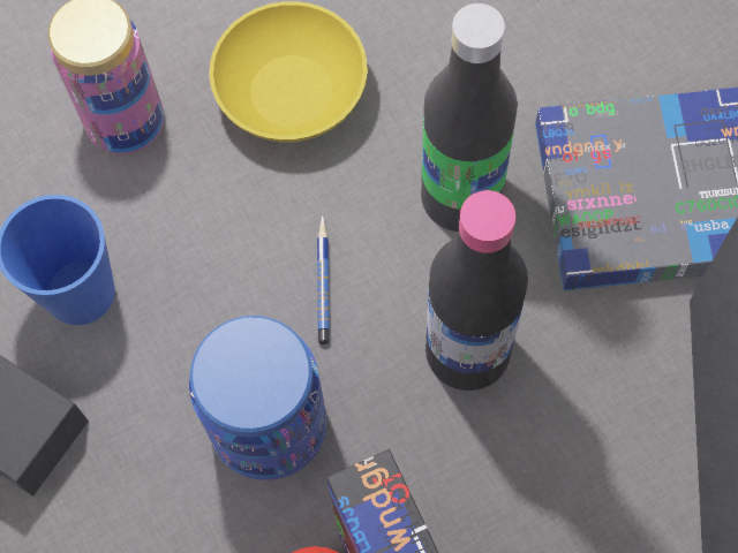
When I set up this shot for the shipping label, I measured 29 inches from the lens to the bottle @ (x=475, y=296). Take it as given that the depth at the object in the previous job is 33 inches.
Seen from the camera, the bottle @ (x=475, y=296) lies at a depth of 29 inches.
